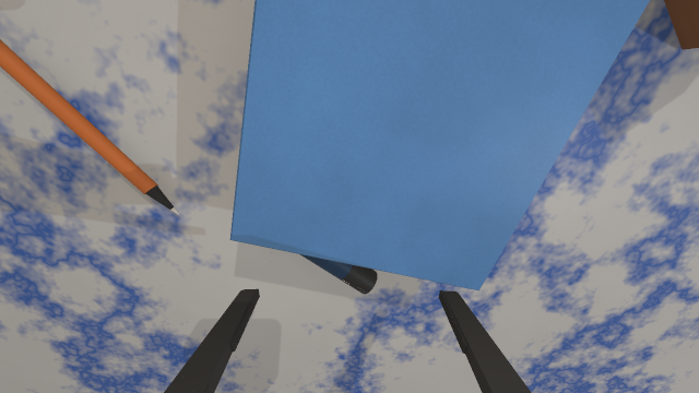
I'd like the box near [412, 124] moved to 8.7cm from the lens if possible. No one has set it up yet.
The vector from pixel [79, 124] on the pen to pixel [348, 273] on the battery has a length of 13.7cm.
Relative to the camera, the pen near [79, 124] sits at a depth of 10.9cm.
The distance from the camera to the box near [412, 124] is 8.1cm.
